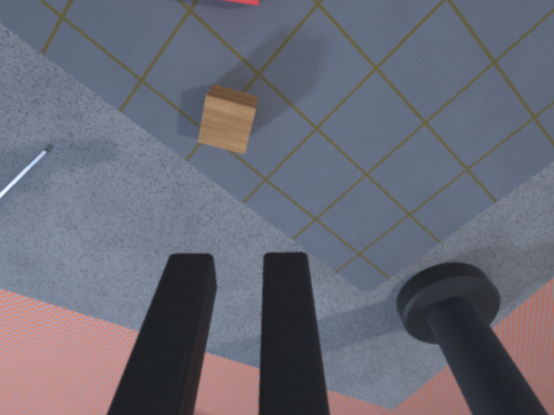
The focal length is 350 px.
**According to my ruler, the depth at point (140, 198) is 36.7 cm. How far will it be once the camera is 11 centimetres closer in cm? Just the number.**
25.7

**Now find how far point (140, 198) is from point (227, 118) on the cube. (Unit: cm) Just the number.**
14.6

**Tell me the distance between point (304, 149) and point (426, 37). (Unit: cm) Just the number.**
13.8

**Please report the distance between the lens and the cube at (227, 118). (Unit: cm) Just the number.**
28.3

